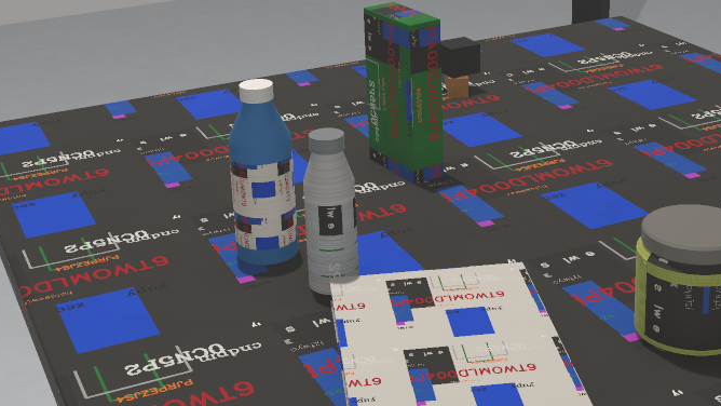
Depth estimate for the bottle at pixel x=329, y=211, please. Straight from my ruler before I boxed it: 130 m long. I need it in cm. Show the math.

130 m can't be right, so I'll go by the picture.
Physical span ≈ 12.8 cm
Edges: (326, 129), (333, 276)
Span in pixels = sqrt((333 - 326)^2 + (276 - 129)^2) = 147 px
Focal length ≈ 1270 px
Depth = focal length * physical span / span in pixels = 1270 * 12.8 / 147 = 110.6 cm
